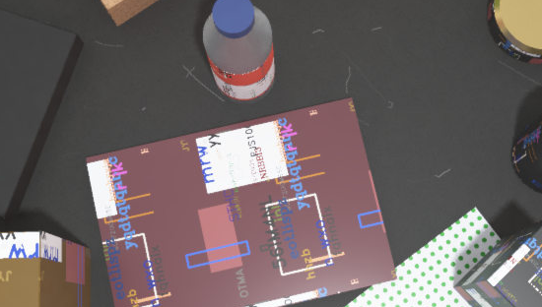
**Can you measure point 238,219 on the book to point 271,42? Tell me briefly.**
Around 16.5 cm.

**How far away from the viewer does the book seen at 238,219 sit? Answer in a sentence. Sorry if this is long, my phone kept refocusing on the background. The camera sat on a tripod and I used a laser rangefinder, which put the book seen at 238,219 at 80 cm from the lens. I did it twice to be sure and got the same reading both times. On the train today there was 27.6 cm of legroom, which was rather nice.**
The answer is 80 cm.

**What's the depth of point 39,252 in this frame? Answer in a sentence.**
The camera is 64.6 cm from point 39,252.

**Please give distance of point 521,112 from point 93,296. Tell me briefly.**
40.7 cm

